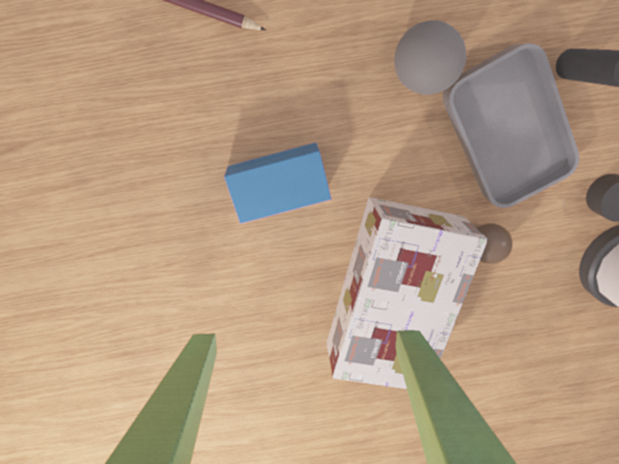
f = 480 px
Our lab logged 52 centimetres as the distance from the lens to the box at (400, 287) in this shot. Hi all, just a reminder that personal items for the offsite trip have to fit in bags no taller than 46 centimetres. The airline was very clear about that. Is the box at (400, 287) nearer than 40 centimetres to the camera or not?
No
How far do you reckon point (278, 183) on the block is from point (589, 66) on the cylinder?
32 centimetres
